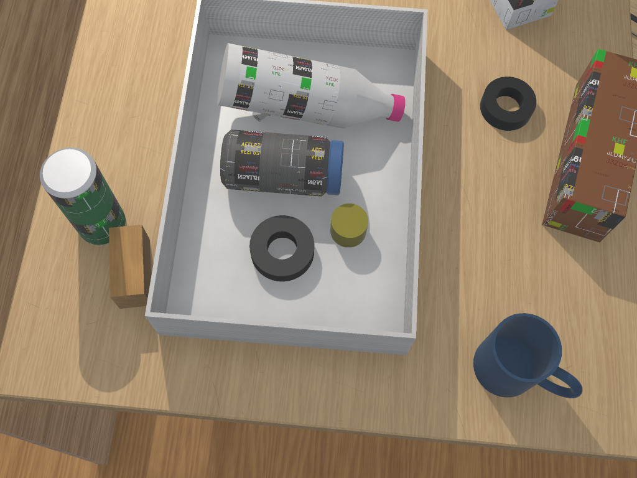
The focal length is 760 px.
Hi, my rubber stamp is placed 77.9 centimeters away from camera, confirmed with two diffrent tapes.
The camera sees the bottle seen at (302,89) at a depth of 81.9 centimeters.
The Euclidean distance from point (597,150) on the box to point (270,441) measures 103.8 centimeters.
